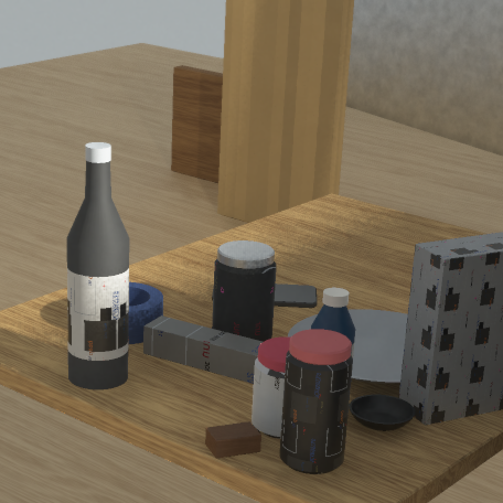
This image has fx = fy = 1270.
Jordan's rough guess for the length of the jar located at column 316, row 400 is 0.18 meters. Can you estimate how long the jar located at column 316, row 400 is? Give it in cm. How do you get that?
Depth ~ 138.0 cm
Endpoints: (310, 474), (321, 329)
Size in the image = sqrt((321 - 310)**2 + (474 - 329)**2) = 145 px
Physical size = depth * size in the image / focal length = 138.0 * 145 / 1270 = 15.8 cm
